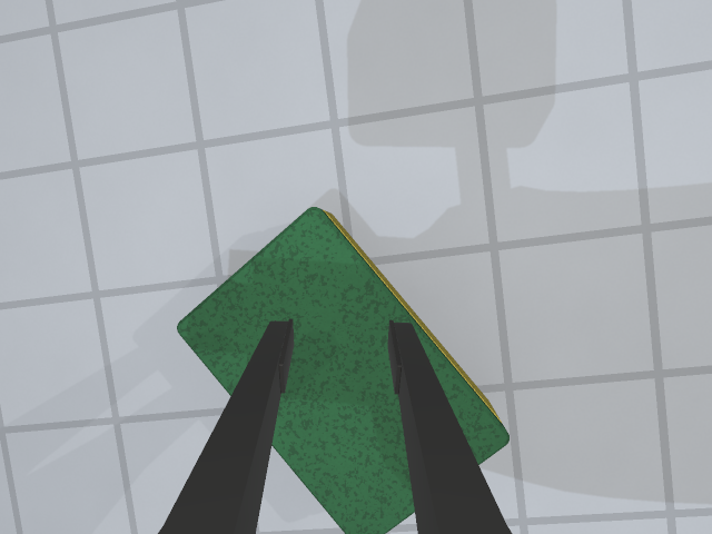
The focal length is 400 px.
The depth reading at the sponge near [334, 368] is 11.5 cm.
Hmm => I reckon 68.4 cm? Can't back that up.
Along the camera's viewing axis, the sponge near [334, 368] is 11.5 cm out.
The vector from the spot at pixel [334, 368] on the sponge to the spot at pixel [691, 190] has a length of 12.4 cm.
